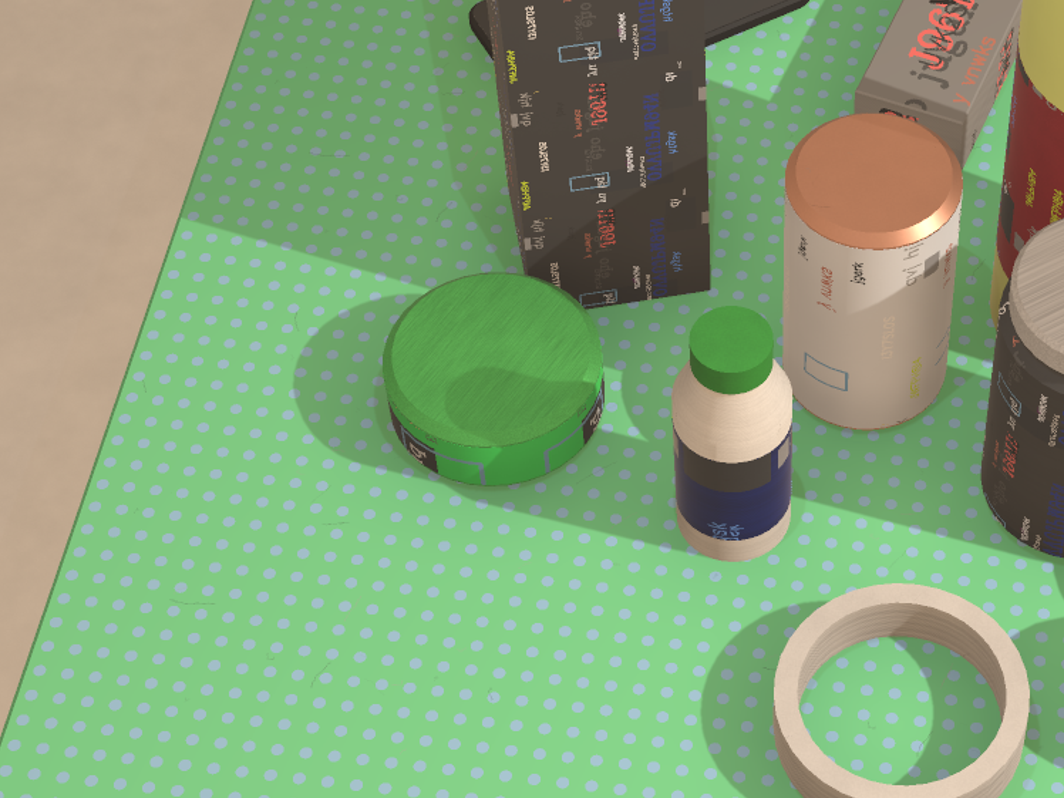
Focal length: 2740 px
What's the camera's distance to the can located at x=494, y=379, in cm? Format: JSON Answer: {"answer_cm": 105.7}
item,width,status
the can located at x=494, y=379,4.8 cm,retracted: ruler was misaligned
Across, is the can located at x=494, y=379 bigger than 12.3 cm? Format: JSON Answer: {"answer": false}
